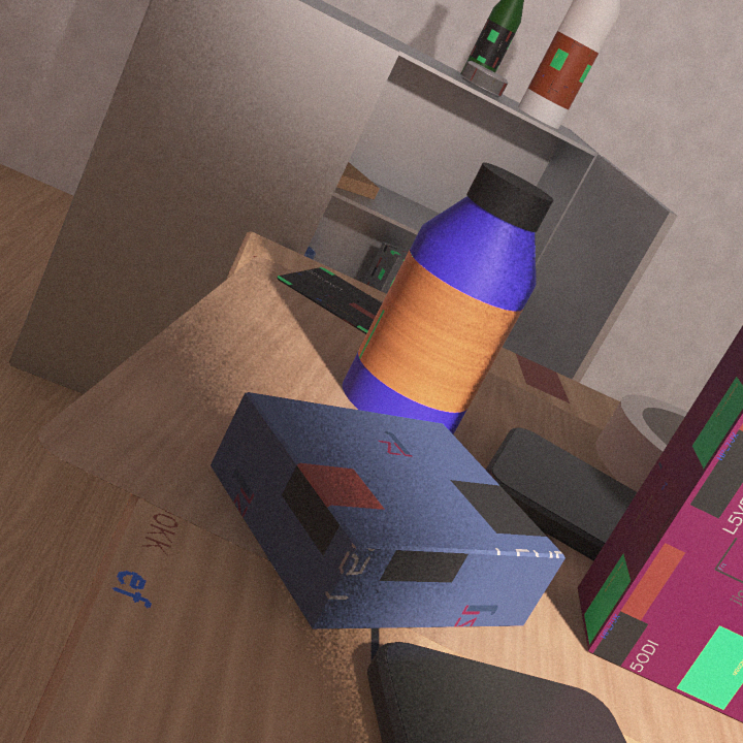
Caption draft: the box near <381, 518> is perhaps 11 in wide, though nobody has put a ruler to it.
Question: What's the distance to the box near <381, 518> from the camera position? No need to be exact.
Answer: Close to 11 in.

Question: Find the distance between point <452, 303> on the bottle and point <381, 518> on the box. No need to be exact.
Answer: About 5 in, straight-line.

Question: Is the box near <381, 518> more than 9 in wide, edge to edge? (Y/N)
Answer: N.

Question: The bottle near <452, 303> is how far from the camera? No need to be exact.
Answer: That's 15 in.

